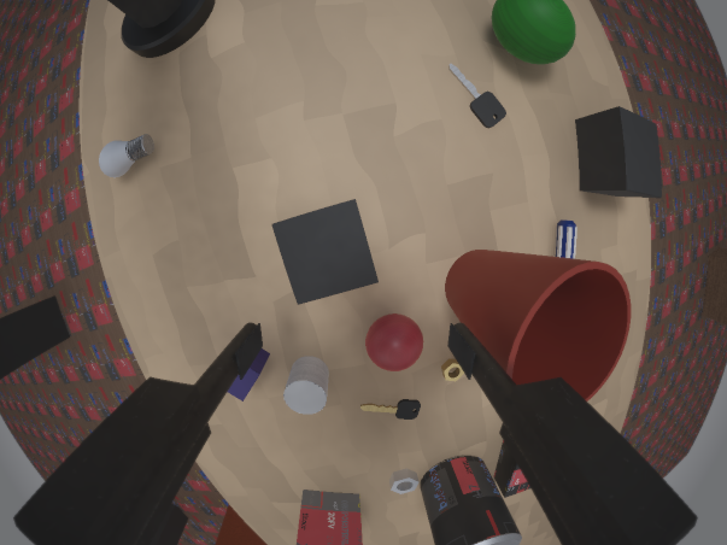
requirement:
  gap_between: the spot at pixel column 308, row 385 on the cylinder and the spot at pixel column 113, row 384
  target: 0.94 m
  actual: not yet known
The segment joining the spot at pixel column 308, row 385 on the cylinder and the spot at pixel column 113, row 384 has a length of 1.72 m.
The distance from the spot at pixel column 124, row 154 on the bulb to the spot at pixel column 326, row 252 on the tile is 0.17 m.
